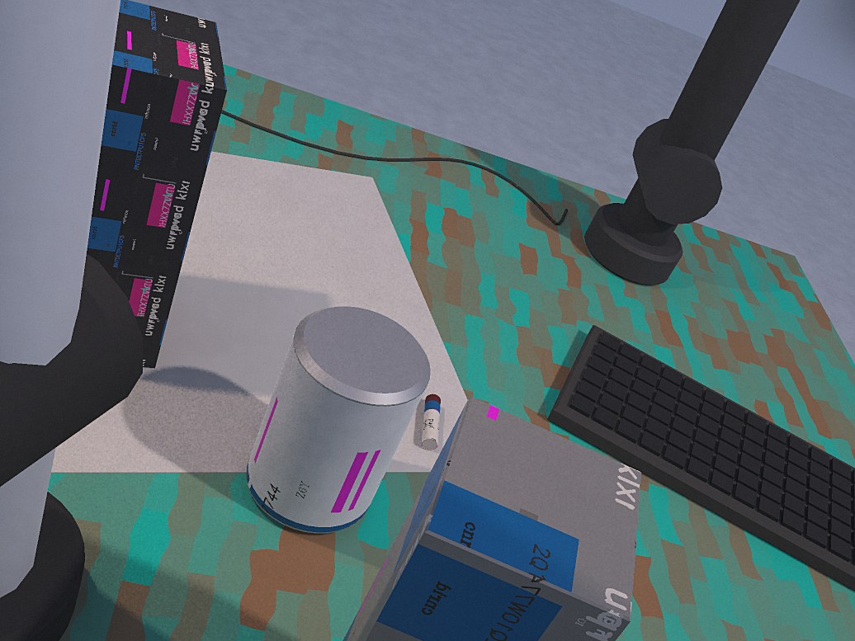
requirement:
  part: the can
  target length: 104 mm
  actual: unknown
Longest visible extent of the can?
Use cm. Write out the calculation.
Distance ≈ 52.5 cm
Endpoints: (297, 529), (378, 312)
Apparent size = sqrt((378 - 297)^2 + (529 - 312)^2) = 232 px
Focal length ≈ 970 px
Actual size = distance * apparent size / focal length = 52.5 * 232 / 970 = 12.6 cm
